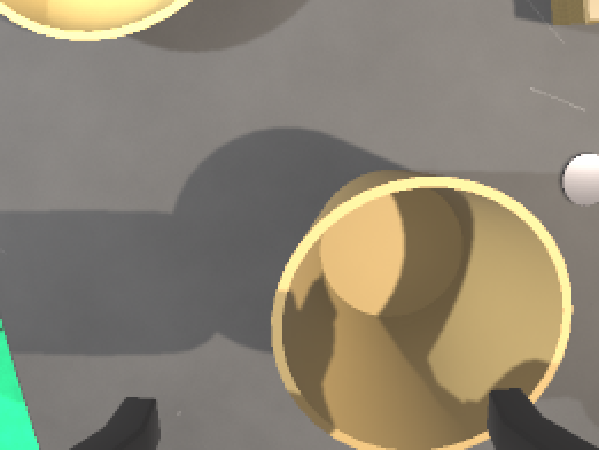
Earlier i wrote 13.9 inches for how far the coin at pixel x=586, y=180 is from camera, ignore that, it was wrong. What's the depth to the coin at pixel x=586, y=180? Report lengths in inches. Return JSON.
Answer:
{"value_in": 11.1}
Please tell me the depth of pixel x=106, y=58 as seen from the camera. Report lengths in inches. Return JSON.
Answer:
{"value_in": 10.7}
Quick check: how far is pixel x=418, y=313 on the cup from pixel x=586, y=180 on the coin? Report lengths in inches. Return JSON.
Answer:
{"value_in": 3.4}
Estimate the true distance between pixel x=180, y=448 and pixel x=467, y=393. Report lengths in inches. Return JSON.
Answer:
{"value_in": 5.5}
